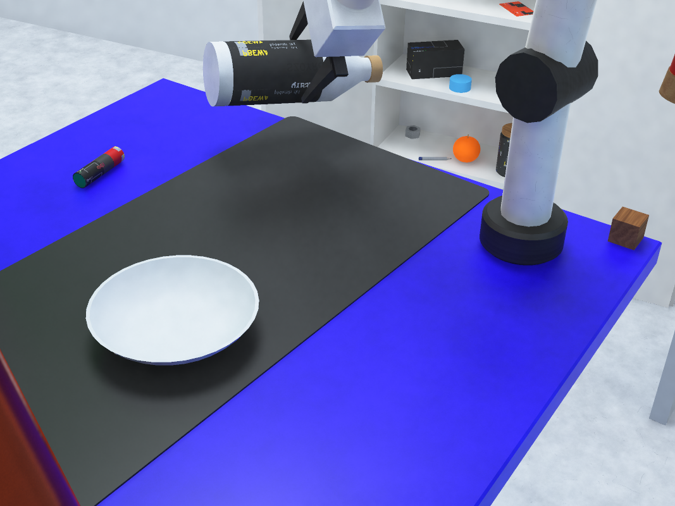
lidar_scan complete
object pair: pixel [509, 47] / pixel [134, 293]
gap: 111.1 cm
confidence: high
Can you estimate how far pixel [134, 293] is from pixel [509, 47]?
According to the information above, 111.1 cm.
